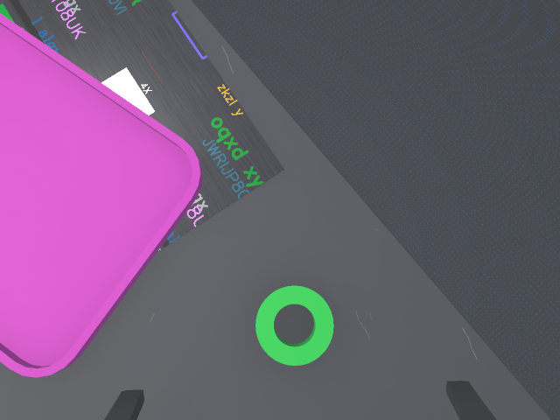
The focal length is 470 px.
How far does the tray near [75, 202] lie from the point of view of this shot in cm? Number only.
39.3
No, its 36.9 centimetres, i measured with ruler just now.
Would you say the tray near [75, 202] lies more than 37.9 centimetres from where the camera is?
nope
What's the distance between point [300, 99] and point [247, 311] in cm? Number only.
84
